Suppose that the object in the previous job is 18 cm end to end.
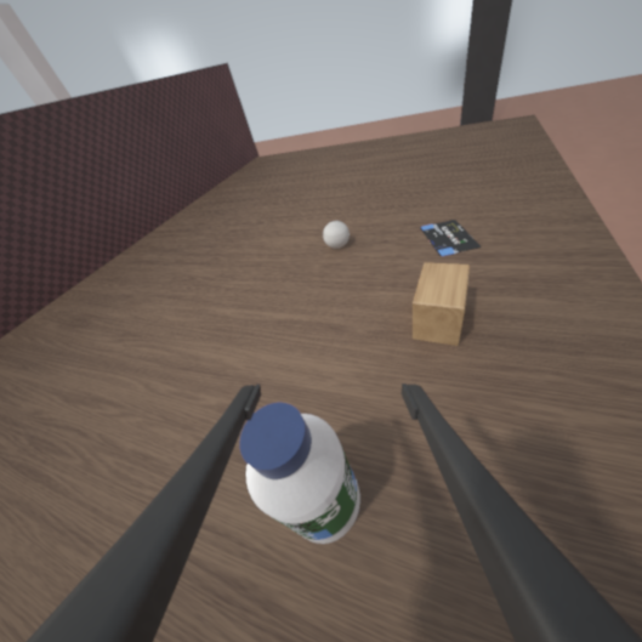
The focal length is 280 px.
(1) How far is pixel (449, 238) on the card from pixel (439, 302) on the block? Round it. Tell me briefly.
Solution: About 20 cm, straight-line.
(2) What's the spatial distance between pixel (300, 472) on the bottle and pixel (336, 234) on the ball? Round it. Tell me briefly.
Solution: About 34 cm apart.
